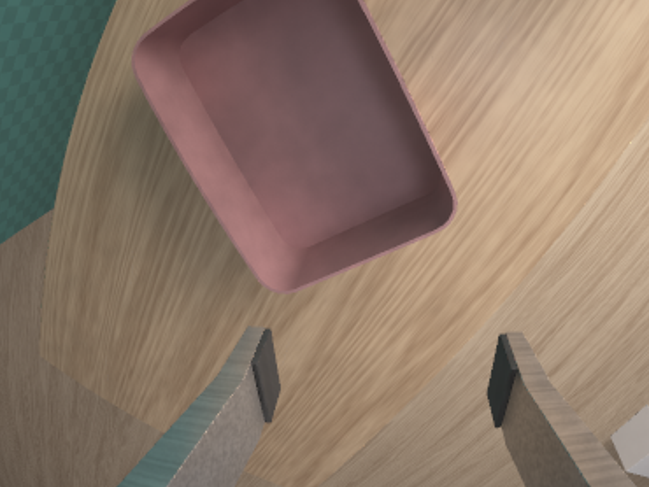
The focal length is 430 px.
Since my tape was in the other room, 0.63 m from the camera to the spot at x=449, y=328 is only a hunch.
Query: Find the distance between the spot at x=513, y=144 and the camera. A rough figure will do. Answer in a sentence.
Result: The distance from the camera to the spot at x=513, y=144 is 0.39 m.
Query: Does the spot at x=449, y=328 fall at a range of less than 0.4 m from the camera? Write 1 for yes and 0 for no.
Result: 0
